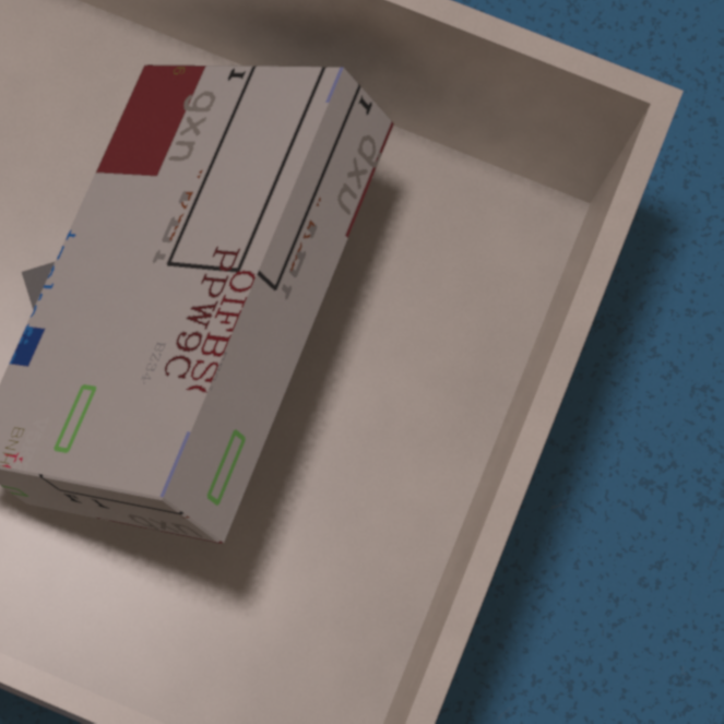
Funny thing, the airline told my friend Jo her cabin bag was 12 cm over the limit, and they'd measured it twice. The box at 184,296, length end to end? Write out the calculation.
Depth ~ 73.8 cm
Opposite edges: (88, 515), (271, 66)
Size in pixels = sqrt((271 - 88)**2 + (515 - 66)**2) = 485 px
Focal length ~ 2150 px
Physical size = depth * size in pixels / focal length = 73.8 * 485 / 2150 = 16.6 cm
